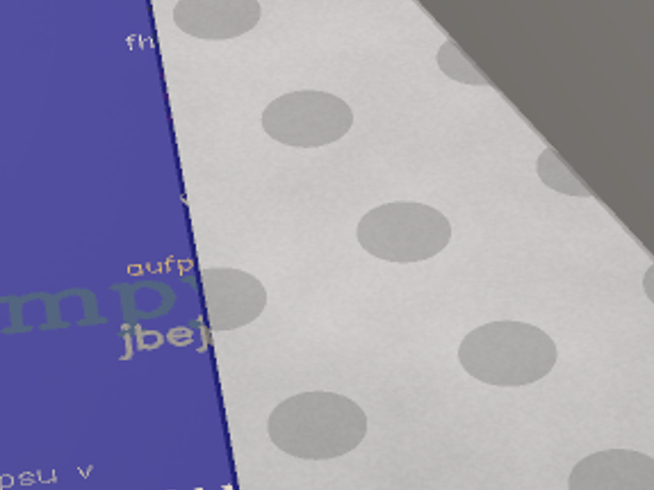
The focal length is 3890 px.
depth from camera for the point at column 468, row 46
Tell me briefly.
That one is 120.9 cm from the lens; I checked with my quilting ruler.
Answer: That's 120.9 cm.
